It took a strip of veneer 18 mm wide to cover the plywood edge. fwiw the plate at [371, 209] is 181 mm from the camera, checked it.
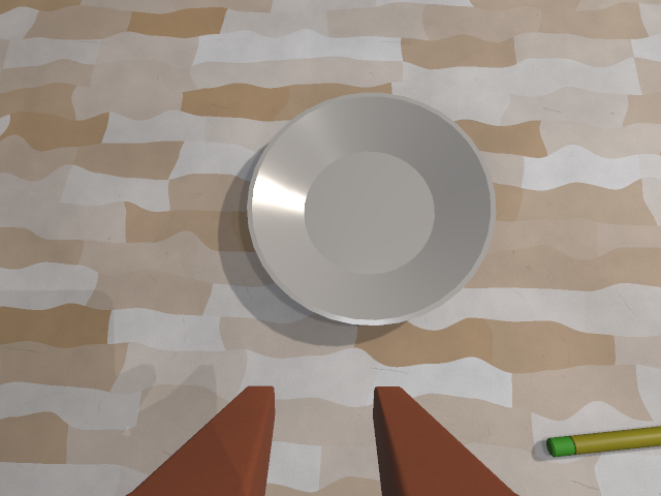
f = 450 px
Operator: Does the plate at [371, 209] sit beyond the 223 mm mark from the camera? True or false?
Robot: False
